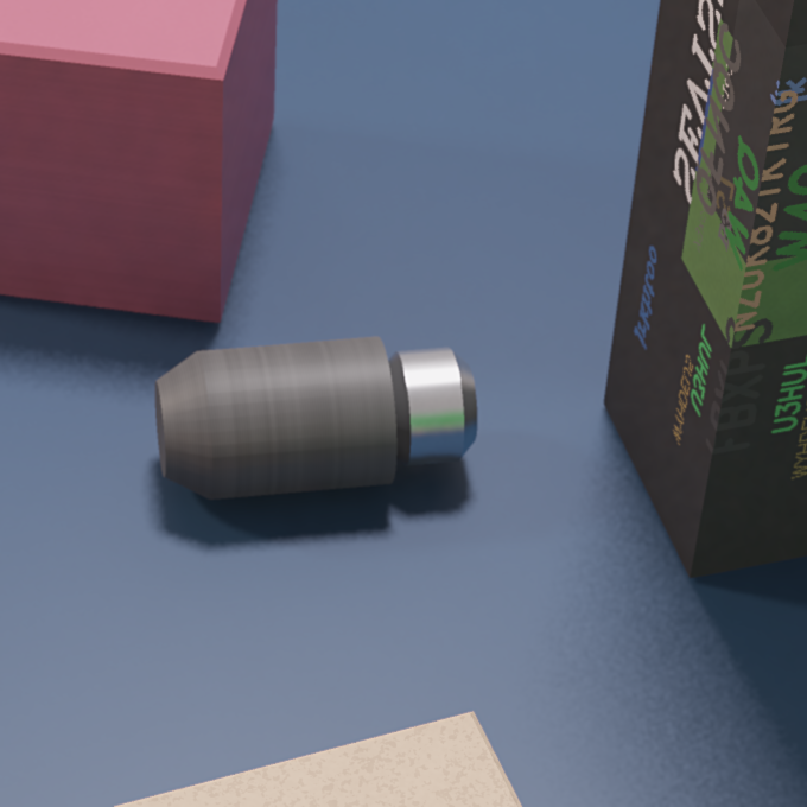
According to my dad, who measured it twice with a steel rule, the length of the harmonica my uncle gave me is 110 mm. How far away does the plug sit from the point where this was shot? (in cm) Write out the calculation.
Physical size ≈ 5.1 cm
Endpoints: (156, 429), (476, 402)
Size in the image = √((476 - 156)² + (429 - 402)²) = 321 px
Focal length ≈ 2910 px
Depth = focal length · physical size / size in the image = 2910 · 5.1 / 321 = 46.2 cm
